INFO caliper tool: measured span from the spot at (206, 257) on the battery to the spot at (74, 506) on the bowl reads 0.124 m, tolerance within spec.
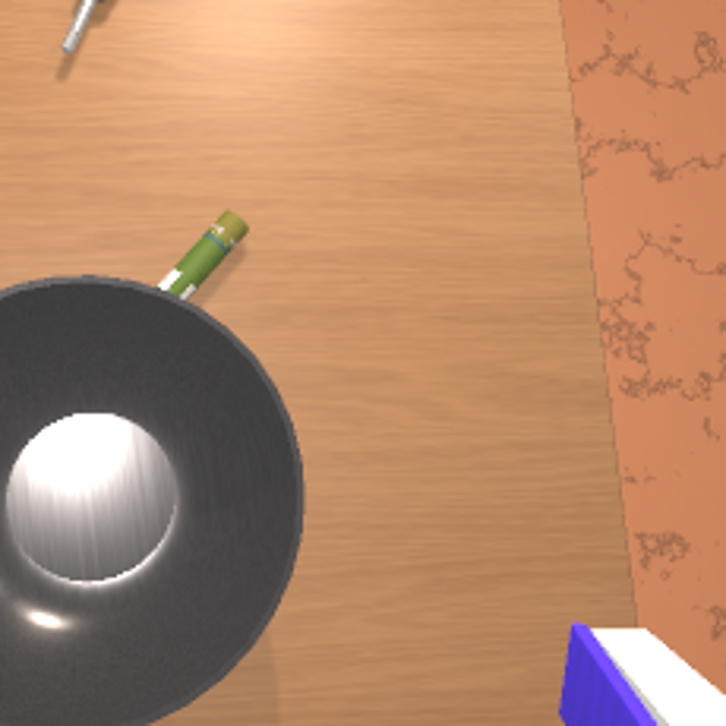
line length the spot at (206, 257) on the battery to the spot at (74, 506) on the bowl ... 0.124 m
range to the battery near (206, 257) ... 0.341 m
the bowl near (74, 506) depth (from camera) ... 0.316 m
